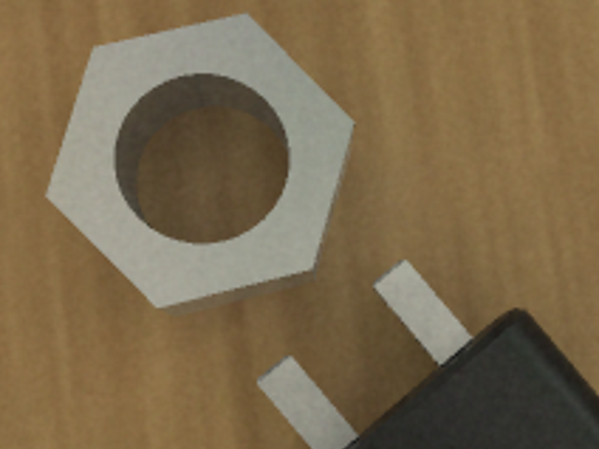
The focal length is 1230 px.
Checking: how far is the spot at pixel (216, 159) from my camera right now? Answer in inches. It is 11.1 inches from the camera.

It's 11.1 inches, as stated.

